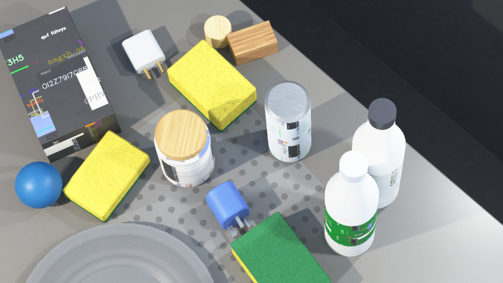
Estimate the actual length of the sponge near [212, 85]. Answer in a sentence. It's about 0.1 meters long.
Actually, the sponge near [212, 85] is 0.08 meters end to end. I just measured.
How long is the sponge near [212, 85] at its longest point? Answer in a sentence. That's given as 0.08 meters.
